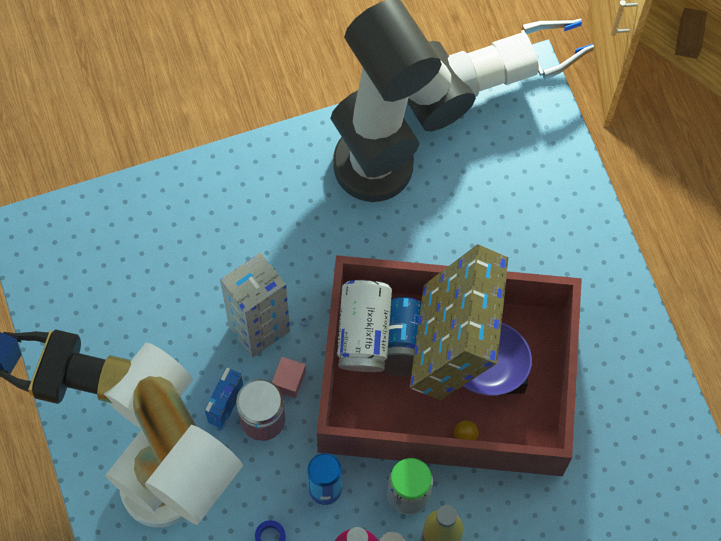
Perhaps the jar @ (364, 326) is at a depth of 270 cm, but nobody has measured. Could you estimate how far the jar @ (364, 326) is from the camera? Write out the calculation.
Physical span ≈ 14.2 cm
Opposite edges: (361, 370), (367, 280)
Apparent span = √((367 - 361)² + (370 - 280)²) = 90 px
Focal length ≈ 1690 px
Depth = focal length · physical span / apparent span = 1690 · 14.2 / 90 = 266.6 cm
